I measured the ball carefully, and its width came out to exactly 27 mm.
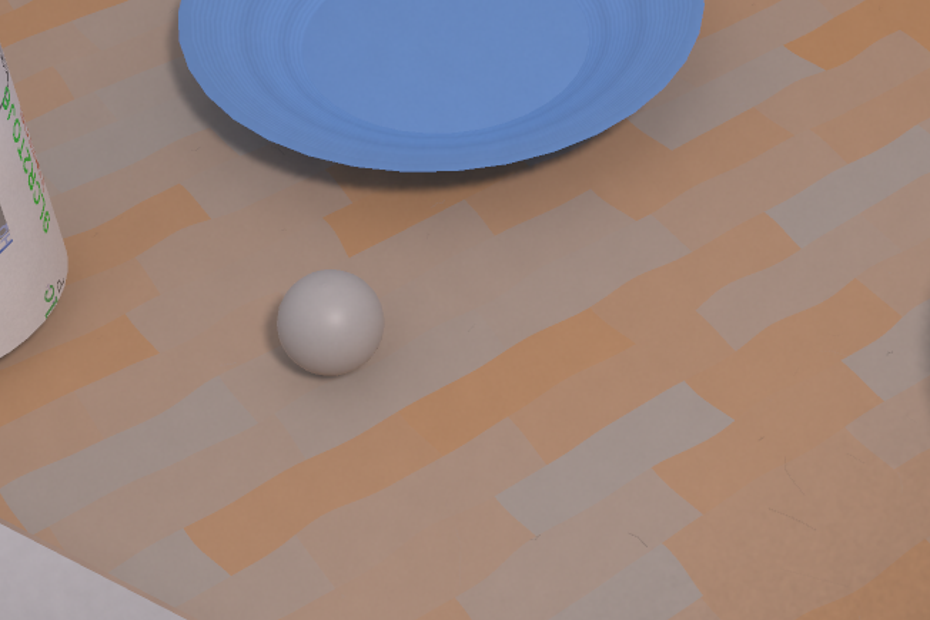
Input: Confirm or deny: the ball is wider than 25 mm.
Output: Yes.
